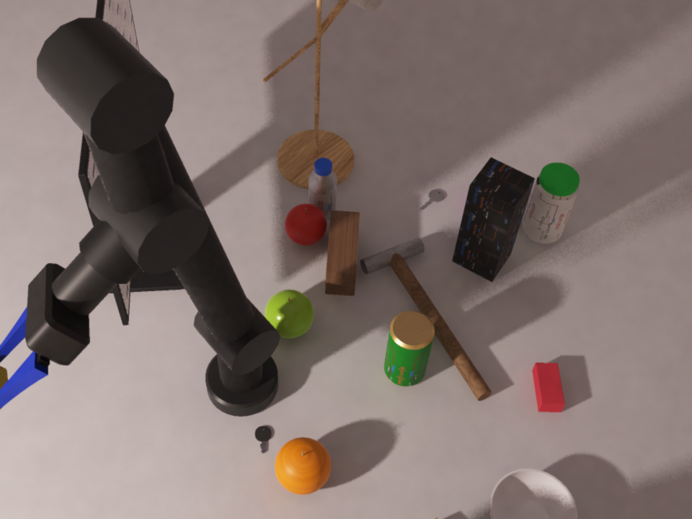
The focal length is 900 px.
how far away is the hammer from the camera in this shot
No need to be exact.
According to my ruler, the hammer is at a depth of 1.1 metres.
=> 1.1 metres.
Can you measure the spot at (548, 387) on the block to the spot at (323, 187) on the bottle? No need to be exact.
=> 0.4 metres.
